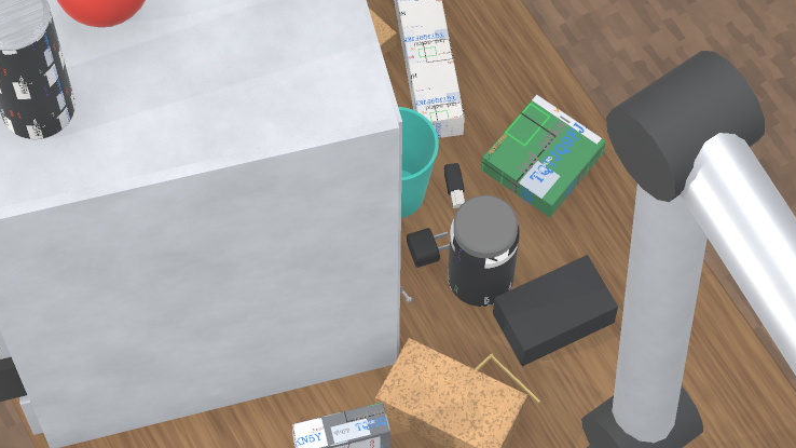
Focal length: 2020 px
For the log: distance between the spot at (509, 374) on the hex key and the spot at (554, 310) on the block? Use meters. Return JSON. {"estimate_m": 0.07}
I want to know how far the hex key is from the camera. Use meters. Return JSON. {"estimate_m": 1.85}
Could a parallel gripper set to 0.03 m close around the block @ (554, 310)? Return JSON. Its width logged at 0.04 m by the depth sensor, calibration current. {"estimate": false}
